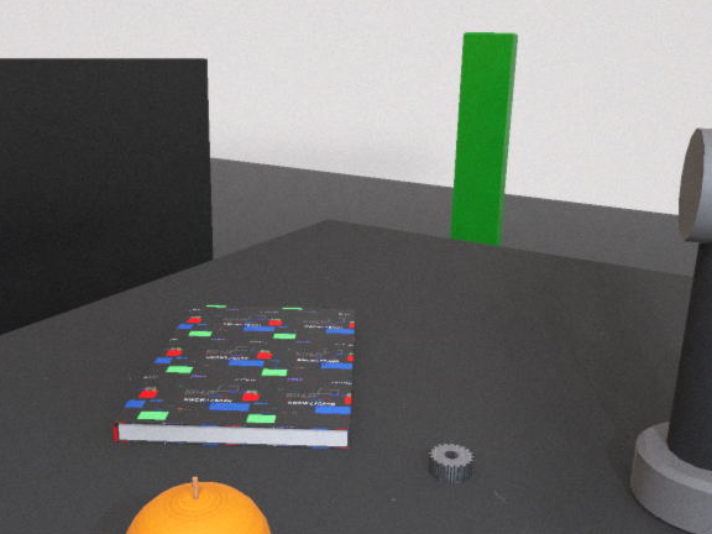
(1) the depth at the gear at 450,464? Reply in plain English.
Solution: About 17.9 in from the camera.
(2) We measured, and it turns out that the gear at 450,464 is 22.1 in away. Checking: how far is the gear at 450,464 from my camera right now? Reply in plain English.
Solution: The camera is 22.1 in from the gear at 450,464.
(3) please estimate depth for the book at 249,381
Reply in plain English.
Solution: 26.8 in from the camera.
